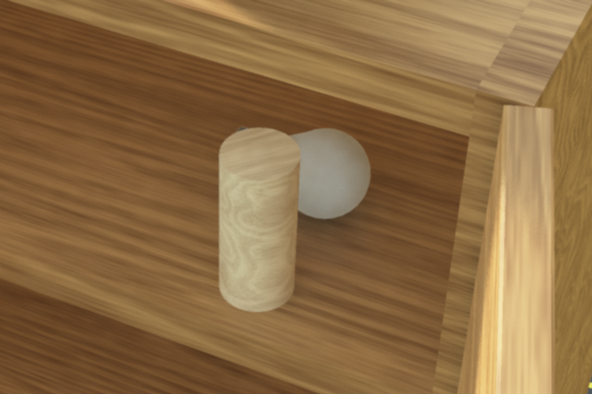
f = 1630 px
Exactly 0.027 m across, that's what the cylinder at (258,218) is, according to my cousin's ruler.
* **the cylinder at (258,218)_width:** 0.027 m
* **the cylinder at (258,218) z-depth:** 0.564 m
